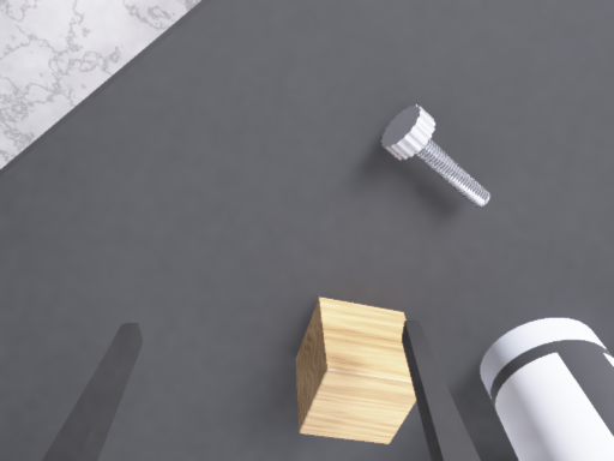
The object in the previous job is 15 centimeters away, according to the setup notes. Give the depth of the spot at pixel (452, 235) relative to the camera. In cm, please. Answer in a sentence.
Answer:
The spot at pixel (452, 235) has a depth from the camera of 20.7 centimeters.
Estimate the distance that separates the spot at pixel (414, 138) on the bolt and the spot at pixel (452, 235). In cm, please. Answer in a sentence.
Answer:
The direct distance between the spot at pixel (414, 138) on the bolt and the spot at pixel (452, 235) works out to 6.5 centimeters.
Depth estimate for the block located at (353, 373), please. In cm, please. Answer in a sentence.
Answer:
Measured from the camera, the block located at (353, 373) is 18.8 centimeters away.
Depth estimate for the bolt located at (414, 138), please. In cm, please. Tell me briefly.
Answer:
The bolt located at (414, 138) sits 16.1 centimeters from the camera.
